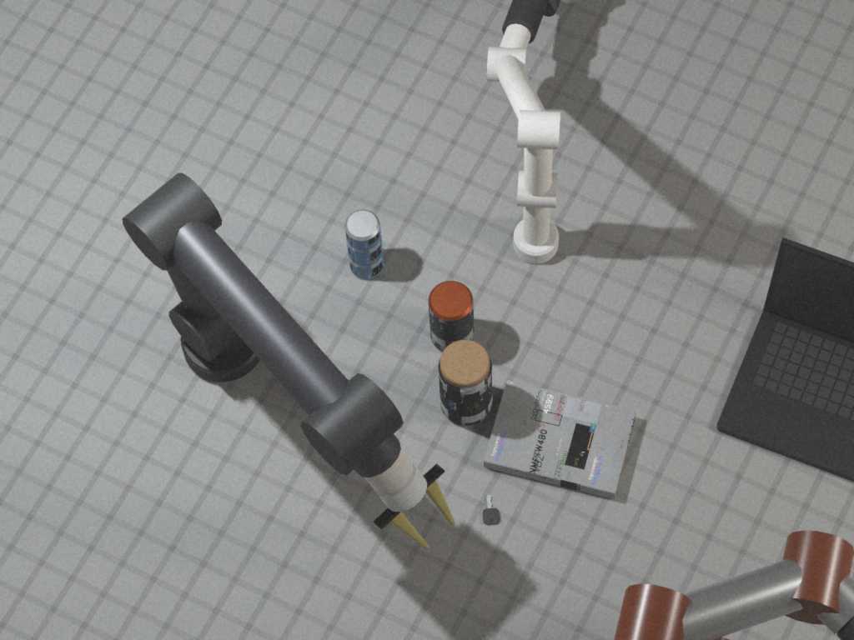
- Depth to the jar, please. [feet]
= 10.4
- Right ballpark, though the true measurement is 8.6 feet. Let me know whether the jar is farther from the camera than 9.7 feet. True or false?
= False.
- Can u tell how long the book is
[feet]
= 0.5
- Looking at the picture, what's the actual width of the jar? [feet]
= 0.2
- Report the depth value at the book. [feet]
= 8.8
